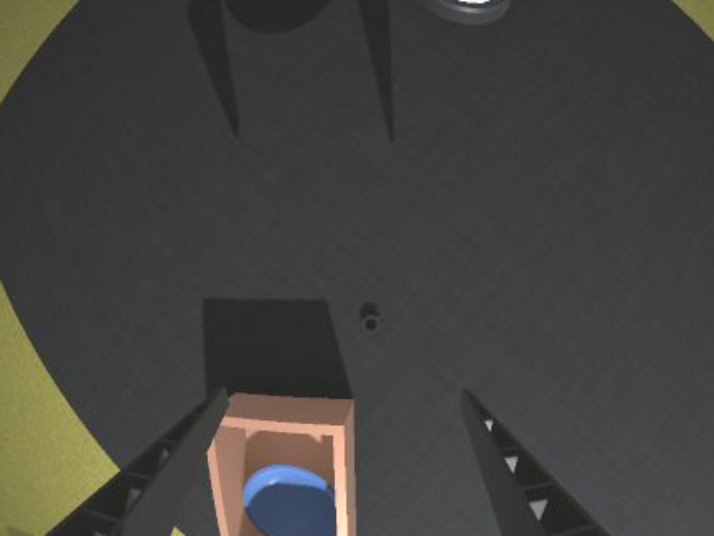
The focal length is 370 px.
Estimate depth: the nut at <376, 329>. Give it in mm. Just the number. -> 258
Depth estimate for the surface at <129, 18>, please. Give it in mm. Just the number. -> 316
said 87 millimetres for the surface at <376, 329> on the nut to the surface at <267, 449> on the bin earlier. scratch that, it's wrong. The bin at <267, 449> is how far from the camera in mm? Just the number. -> 263
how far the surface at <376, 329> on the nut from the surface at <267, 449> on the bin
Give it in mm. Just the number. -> 130
